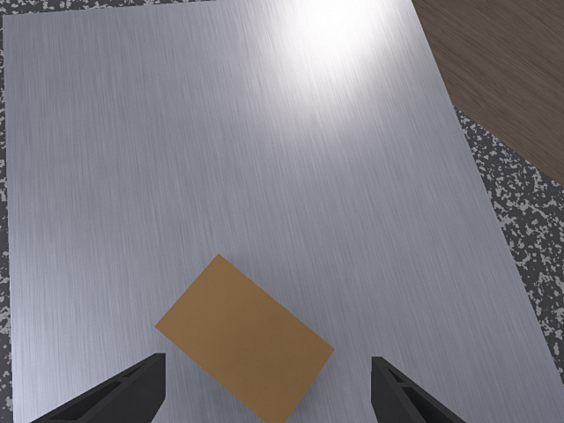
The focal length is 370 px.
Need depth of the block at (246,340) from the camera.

~0.169 metres

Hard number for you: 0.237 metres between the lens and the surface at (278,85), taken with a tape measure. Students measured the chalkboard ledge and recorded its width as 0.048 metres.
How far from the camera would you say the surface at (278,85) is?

0.237 metres

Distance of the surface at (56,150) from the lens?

~0.206 metres

